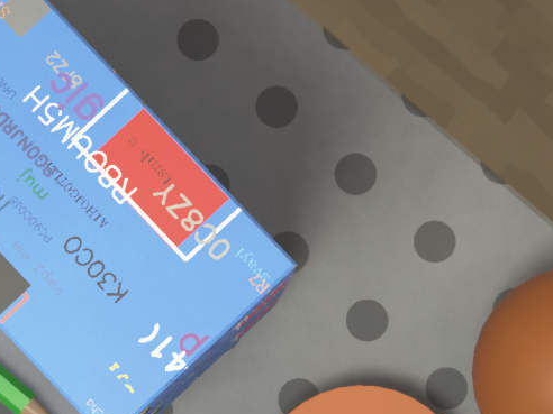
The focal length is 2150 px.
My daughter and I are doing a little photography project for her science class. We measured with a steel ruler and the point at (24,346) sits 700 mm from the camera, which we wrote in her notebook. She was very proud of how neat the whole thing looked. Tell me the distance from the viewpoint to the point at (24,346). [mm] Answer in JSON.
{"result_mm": 700}
